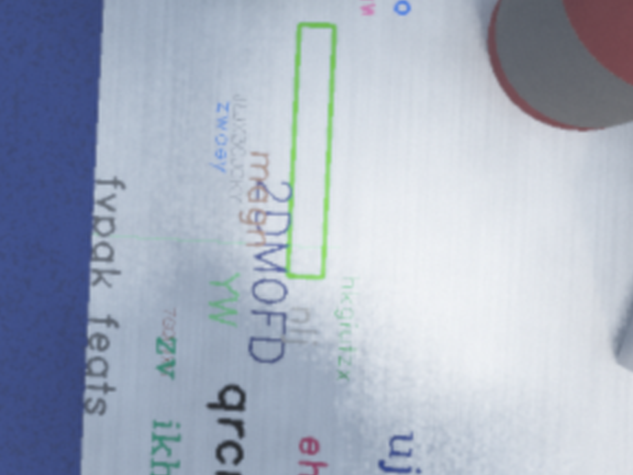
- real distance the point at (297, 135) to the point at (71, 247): 7.7 centimeters.
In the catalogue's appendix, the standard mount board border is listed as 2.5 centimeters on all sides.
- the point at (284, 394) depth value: 31.9 centimeters.
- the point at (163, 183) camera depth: 31.7 centimeters.
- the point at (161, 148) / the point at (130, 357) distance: 6.4 centimeters.
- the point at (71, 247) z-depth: 31.8 centimeters.
